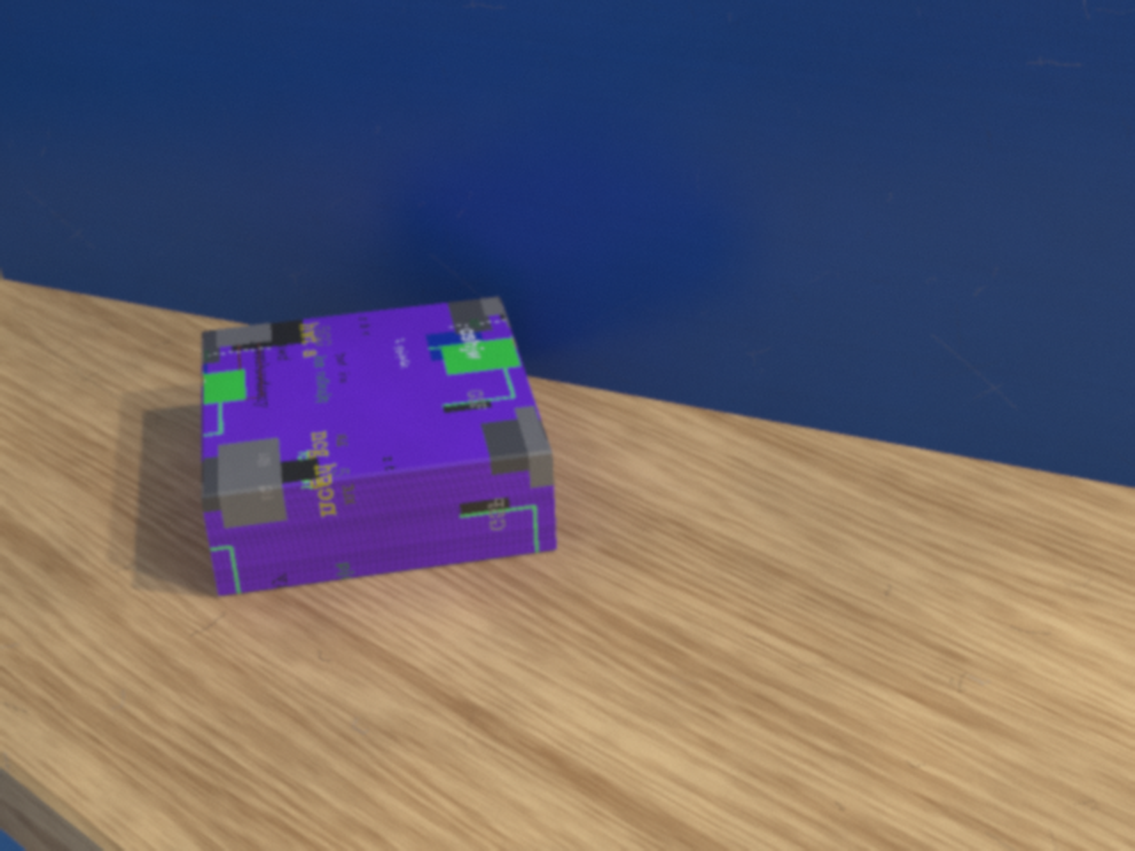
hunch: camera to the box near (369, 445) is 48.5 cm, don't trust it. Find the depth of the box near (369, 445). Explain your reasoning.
True size ≈ 8.8 cm
Edges: (202, 464), (541, 422)
Size in pixels = √((541 - 202)² + (464 - 422)²) = 342 px
Focal length ≈ 1640 px
Depth = focal length · true size / size in pixels = 1640 · 8.8 / 342 = 42.2 cm
